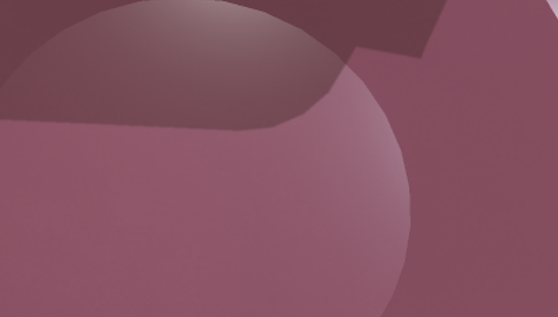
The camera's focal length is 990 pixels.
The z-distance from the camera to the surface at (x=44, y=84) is 16.9 cm.
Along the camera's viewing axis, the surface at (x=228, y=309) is 18.3 cm out.
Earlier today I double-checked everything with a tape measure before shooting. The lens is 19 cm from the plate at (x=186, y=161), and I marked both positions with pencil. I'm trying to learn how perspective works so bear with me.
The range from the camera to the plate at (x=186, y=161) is 19 cm.
